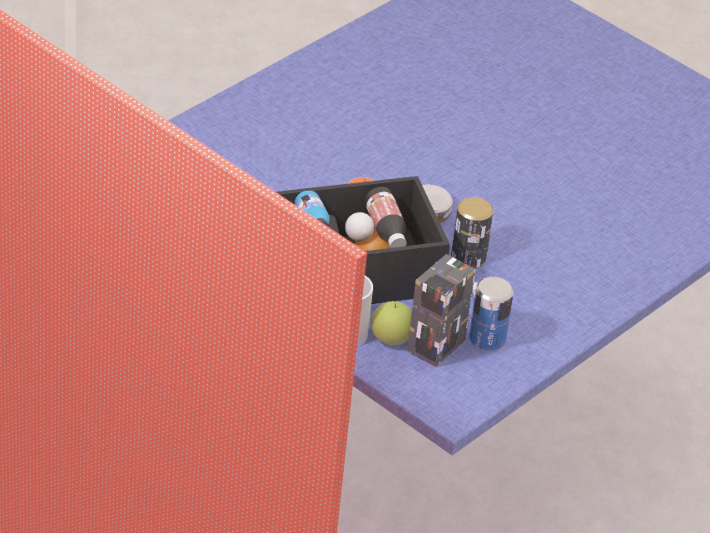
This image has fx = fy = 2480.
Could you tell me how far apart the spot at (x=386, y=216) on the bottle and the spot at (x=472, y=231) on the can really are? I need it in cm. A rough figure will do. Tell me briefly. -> About 16 cm apart.
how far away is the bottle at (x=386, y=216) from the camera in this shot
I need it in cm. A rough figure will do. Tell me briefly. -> Somewhere near 446 cm.
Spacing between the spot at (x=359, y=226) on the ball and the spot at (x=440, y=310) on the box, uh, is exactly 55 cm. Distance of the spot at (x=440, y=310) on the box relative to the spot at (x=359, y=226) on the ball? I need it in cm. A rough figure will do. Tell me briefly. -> According to the information above, 55 cm.
